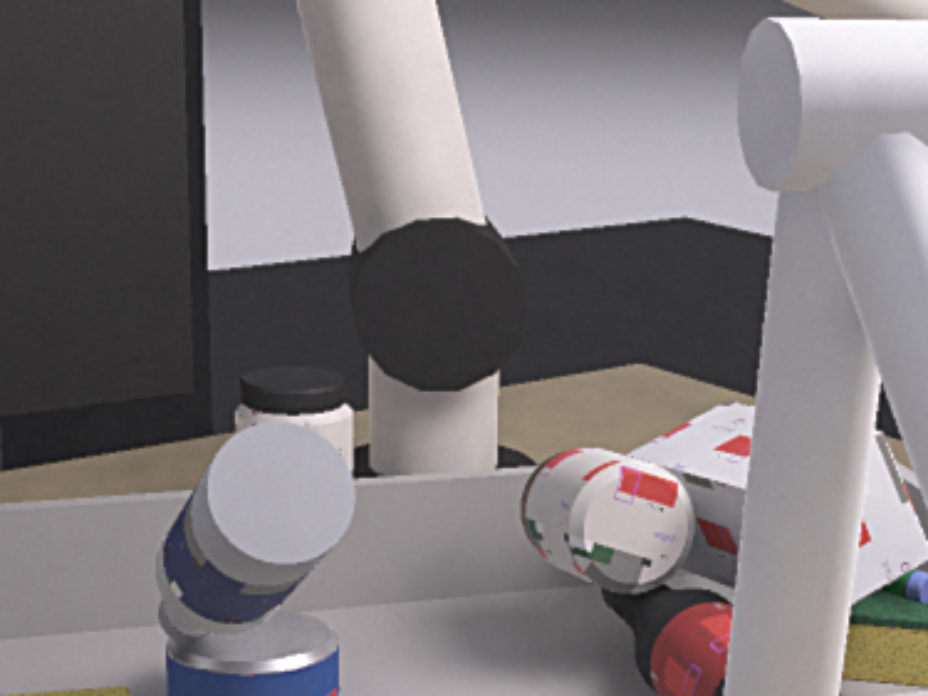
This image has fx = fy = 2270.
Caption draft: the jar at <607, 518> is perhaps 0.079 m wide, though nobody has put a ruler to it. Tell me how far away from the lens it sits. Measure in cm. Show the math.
Real span ≈ 6.6 cm
Edges: (586, 579), (627, 457)
Span in pixels = √((627 − 586)² + (579 − 457)²) = 129 px
Depth = focal length × real span ÷ span in pixels = 2270 × 6.6 ÷ 129 = 116.1 cm
